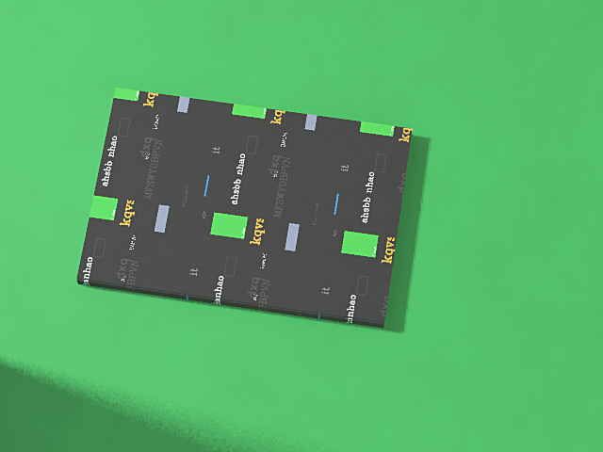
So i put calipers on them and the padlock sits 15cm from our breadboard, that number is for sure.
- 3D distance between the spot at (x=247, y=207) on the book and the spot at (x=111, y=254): 9.2cm
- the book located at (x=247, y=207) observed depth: 118.2cm
